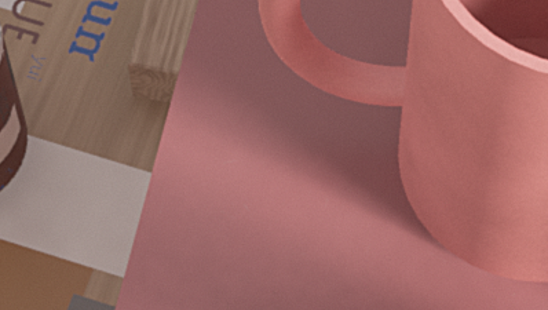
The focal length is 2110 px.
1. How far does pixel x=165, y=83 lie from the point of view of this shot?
The range from the camera to pixel x=165, y=83 is 101.7 centimetres.
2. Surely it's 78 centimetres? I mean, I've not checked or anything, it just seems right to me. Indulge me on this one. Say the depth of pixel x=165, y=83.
The range from the camera to pixel x=165, y=83 is 101.7 centimetres.
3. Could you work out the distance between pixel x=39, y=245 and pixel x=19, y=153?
As the crow flies, pixel x=39, y=245 to pixel x=19, y=153 is 4.5 centimetres.
